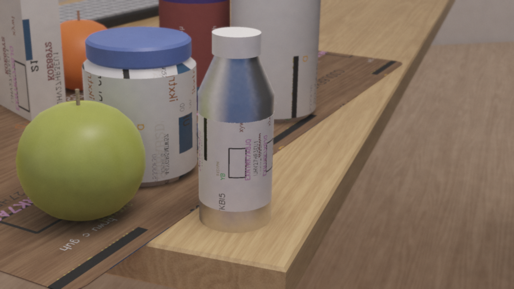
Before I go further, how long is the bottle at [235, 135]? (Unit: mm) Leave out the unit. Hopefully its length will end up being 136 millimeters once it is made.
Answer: 130
